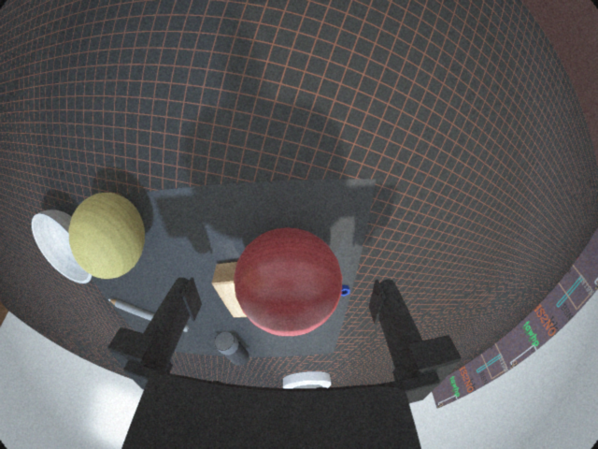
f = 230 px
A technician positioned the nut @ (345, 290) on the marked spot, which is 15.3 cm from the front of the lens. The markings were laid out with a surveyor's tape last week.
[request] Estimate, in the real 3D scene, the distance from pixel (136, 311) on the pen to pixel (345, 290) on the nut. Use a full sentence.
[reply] The distance from pixel (136, 311) on the pen to pixel (345, 290) on the nut is 17.5 cm.
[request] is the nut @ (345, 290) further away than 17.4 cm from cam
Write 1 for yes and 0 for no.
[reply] 0
